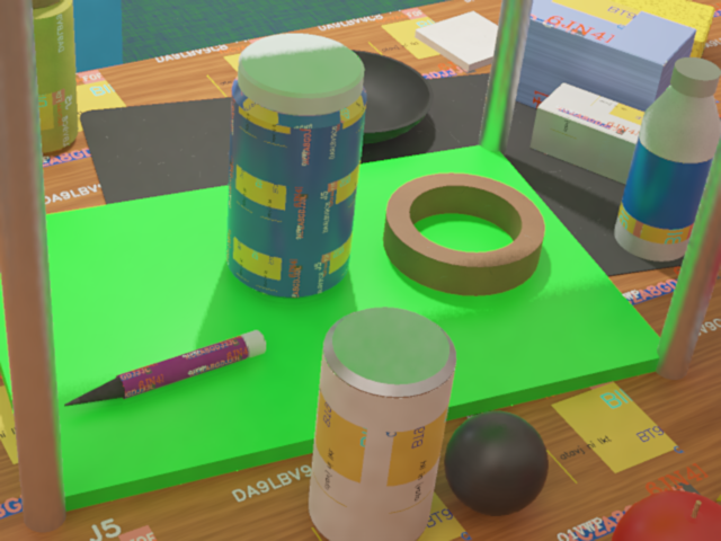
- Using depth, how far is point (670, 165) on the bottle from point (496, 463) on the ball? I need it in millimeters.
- The 3D distance between point (670, 165) on the bottle and point (496, 463) on the ball comes to 287 millimetres.
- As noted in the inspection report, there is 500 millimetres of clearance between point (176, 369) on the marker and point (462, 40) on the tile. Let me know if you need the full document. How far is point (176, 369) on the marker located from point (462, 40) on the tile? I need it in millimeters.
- The direct distance between point (176, 369) on the marker and point (462, 40) on the tile works out to 500 millimetres.
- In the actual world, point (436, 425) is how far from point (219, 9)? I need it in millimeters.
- The Euclidean distance from point (436, 425) to point (219, 9) measures 2185 millimetres.
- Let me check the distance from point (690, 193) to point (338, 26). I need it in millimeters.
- The straight-line distance between point (690, 193) and point (338, 26) is 394 millimetres.
